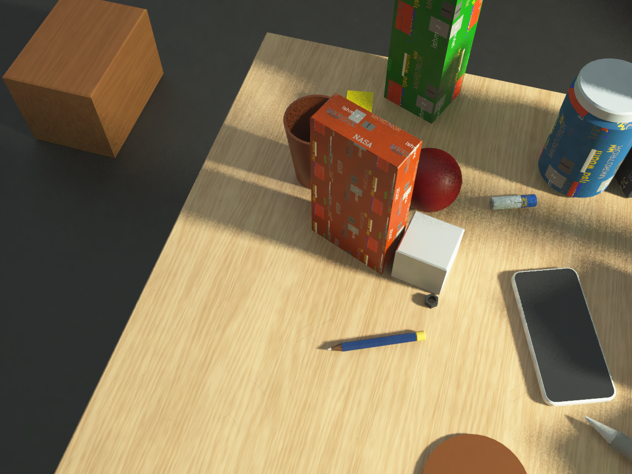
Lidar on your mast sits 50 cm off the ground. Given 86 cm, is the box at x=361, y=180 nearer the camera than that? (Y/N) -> Y
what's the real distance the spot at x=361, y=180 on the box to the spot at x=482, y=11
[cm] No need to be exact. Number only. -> 186
